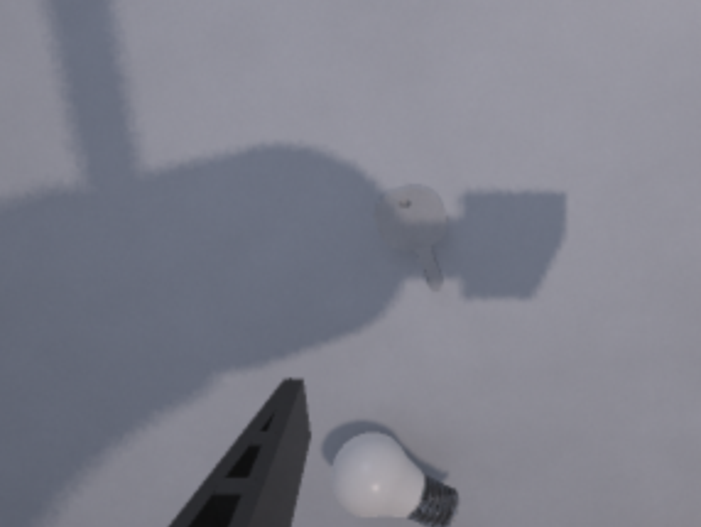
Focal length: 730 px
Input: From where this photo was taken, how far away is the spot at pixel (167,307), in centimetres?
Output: 27.6
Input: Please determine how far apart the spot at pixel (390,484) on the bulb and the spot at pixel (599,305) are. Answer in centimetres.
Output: 9.9
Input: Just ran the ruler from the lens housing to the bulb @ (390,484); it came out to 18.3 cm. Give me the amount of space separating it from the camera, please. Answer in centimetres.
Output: 18.3
